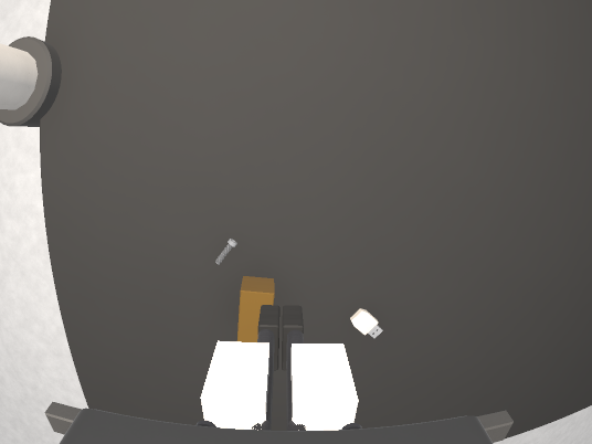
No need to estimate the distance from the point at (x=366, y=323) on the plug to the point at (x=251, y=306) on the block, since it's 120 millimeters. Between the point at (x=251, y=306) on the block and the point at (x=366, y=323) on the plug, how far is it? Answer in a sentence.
From the point at (x=366, y=323) on the plug to the point at (x=251, y=306) on the block it is 120 millimeters.
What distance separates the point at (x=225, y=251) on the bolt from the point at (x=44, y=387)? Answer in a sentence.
From the point at (x=225, y=251) on the bolt to the point at (x=44, y=387) it is 1700 millimeters.
